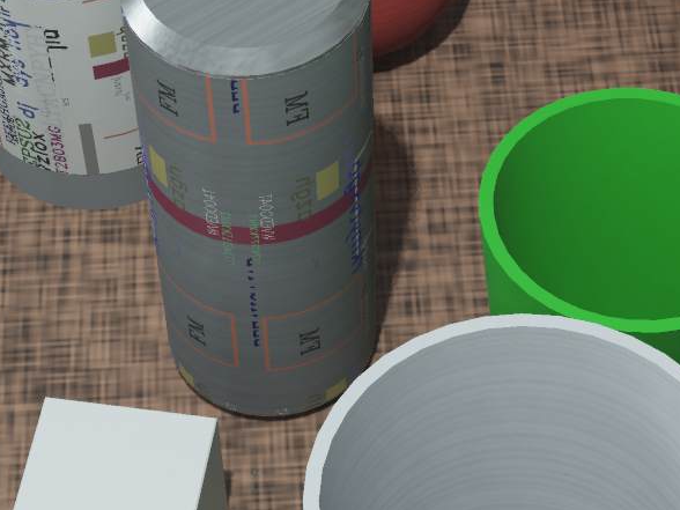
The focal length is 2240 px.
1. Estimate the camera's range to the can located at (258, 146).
18.6 in
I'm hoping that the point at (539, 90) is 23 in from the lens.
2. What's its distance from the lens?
24.6 in
